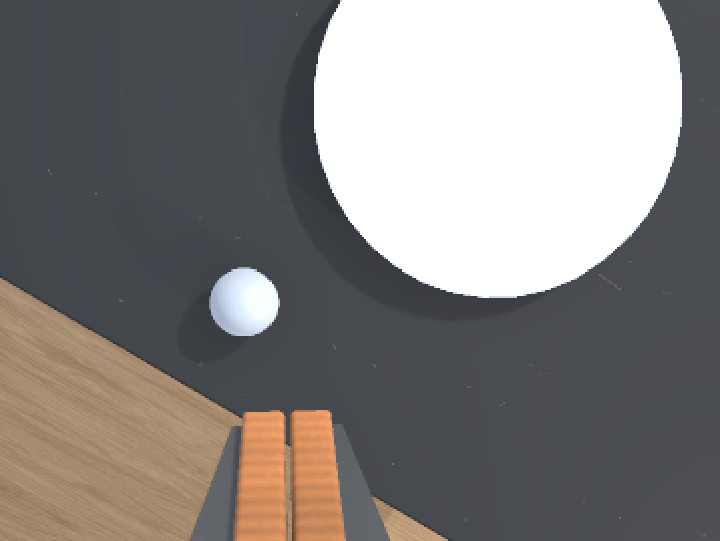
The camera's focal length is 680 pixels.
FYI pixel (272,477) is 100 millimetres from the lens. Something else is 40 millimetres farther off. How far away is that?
140 millimetres.
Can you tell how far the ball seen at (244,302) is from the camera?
462 millimetres.
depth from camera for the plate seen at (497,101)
535 millimetres.
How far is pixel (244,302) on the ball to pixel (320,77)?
168 millimetres.
